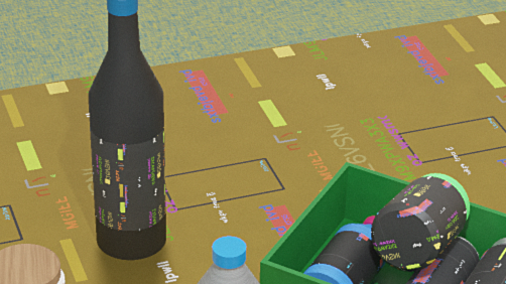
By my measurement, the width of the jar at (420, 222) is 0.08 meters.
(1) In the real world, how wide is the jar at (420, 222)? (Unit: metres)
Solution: 0.08 meters
